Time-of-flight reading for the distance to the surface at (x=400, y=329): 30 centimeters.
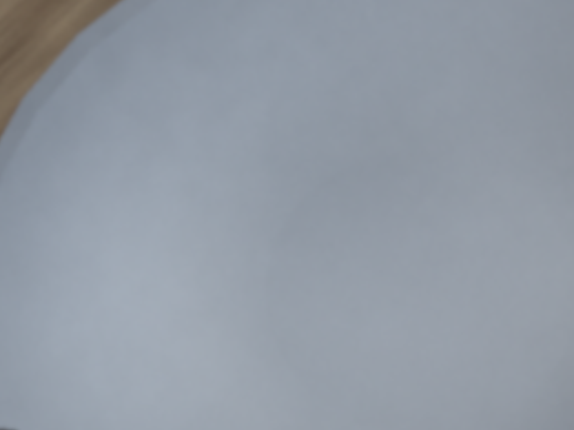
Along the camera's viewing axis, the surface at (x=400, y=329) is 30 centimeters out.
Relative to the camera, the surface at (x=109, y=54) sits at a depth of 24 centimeters.
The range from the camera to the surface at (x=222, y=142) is 28 centimeters.
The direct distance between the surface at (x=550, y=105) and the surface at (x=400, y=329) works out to 8 centimeters.
